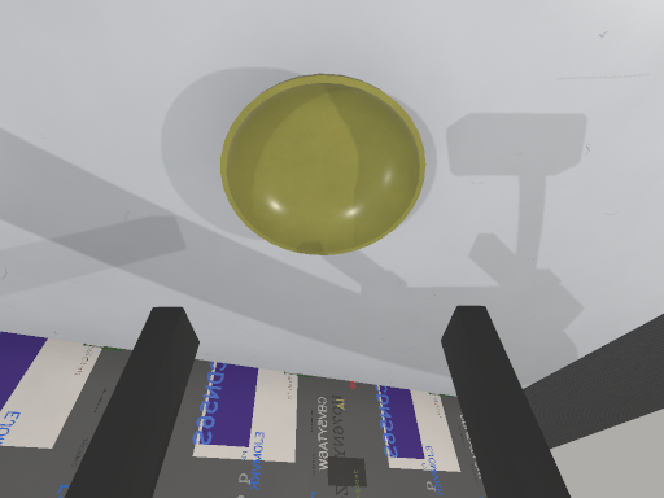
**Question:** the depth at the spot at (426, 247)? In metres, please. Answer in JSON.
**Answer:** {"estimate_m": 0.258}

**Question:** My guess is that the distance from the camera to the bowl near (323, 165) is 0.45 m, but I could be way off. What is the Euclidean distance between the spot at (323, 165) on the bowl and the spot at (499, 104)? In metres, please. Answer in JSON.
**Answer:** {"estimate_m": 0.105}

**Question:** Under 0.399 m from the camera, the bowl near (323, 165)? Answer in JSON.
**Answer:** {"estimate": true}

